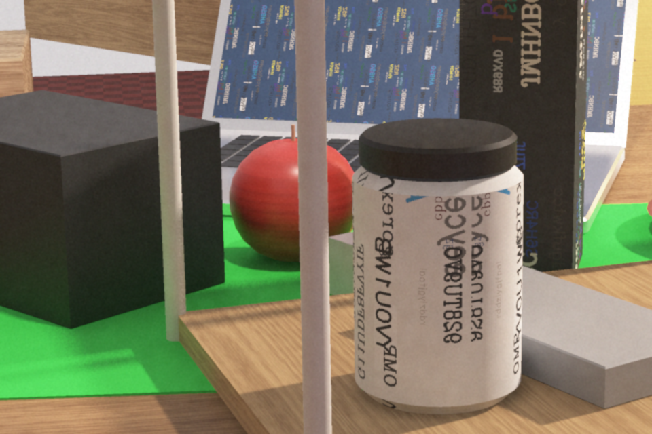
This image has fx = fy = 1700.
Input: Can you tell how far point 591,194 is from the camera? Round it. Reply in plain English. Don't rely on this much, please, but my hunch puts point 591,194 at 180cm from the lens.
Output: Point 591,194 sits about 117cm away.
